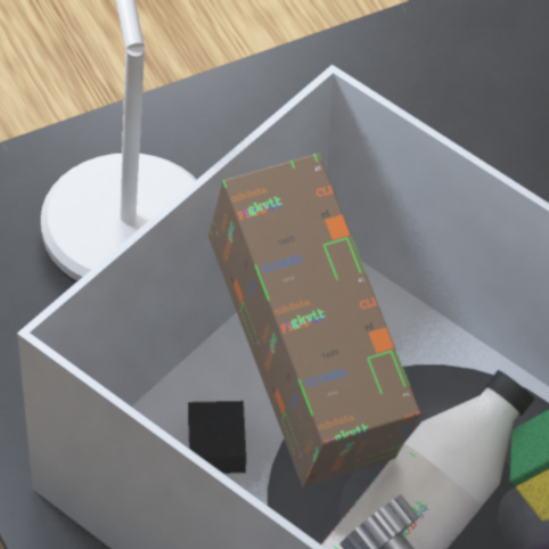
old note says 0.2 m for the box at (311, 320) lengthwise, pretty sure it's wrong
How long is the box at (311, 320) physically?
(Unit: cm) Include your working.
Distance from the camera ≈ 152.1 cm
Endpoints: (256, 171), (367, 466)
Size in the image = √((367 − 256)² + (466 − 171)²) = 315 px
Focal length ≈ 2520 px
Physical size = distance from the camera × size in the image ÷ focal length = 152.1 × 315 ÷ 2520 = 19.0 cm
